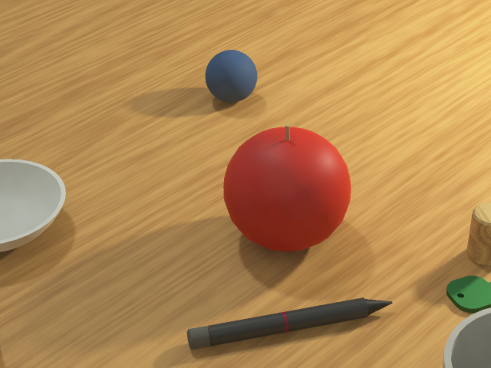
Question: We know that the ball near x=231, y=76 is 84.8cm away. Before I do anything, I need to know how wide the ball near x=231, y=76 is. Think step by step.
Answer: Distance = 84.8 cm (given)
Edge pixels: (206, 84), (256, 67)
Size in the image = sqrt((256 - 206)^2 + (84 - 67)^2) = 53 px
Focal length ≈ 1000 px
Actual size = distance * size in the image / focal length = 84.8 * 53 / 1000 = 4.5 cm
